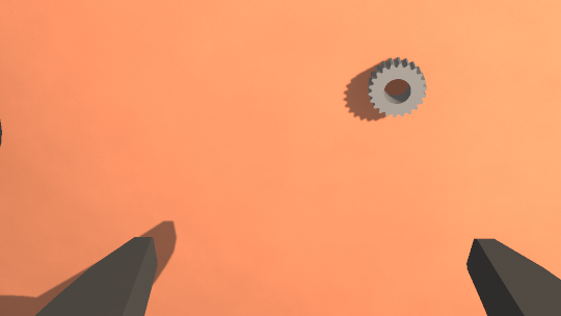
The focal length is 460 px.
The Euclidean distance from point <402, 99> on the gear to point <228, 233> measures 127 mm.
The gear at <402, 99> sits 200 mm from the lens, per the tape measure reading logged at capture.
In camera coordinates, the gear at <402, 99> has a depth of 200 mm.
